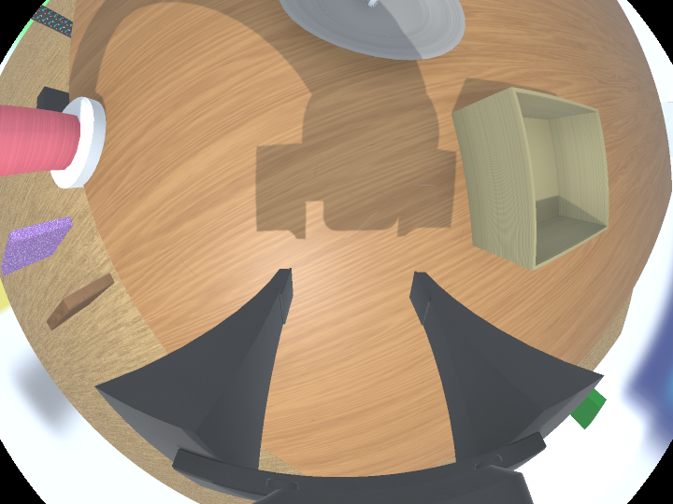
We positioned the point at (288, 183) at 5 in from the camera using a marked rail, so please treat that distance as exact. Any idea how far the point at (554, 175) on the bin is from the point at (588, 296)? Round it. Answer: 8 in
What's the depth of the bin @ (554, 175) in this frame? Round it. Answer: 5 in
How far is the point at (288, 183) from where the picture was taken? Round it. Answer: 5 in
